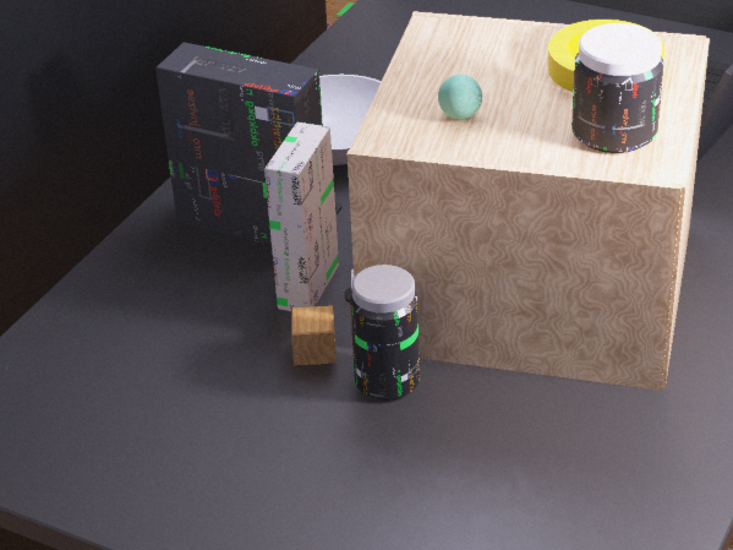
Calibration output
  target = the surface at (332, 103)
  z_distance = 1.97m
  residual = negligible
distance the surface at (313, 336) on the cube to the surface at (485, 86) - 0.3m.
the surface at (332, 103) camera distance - 1.97m.
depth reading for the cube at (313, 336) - 1.58m.
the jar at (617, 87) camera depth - 1.41m.
